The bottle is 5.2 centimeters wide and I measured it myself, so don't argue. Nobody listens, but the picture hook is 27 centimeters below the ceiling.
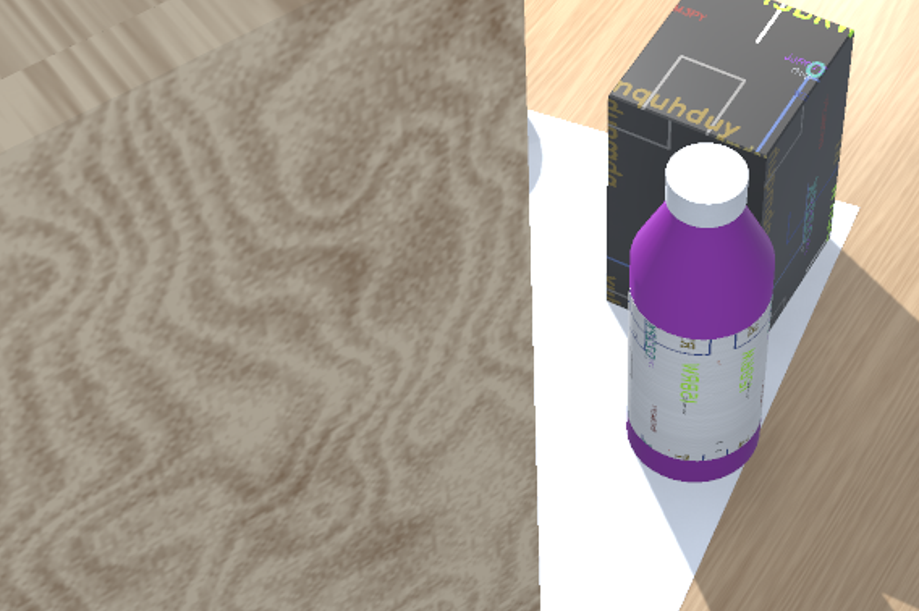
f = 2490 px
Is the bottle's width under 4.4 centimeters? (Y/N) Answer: N
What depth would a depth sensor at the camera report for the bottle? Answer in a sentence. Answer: That's 91.7 centimeters.
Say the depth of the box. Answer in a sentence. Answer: The depth is 95.4 centimeters.
